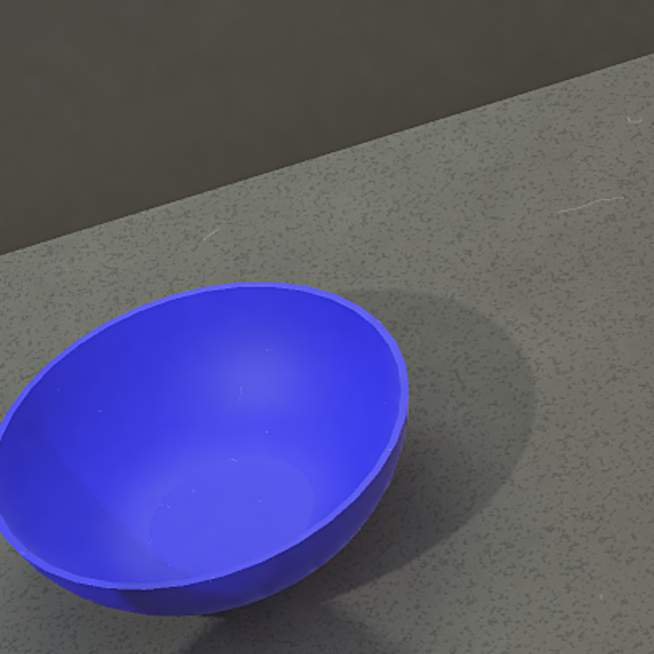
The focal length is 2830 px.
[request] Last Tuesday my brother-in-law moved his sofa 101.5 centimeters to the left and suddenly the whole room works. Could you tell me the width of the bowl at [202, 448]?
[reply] 16.2 centimeters
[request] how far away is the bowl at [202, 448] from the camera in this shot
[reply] 113.6 centimeters
